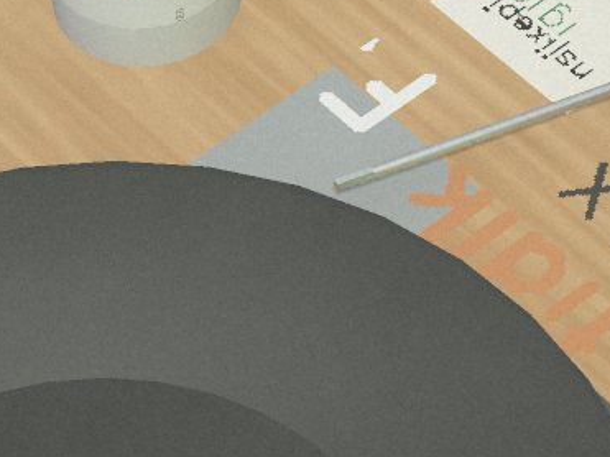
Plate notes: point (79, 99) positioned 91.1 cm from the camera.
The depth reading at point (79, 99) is 91.1 cm.
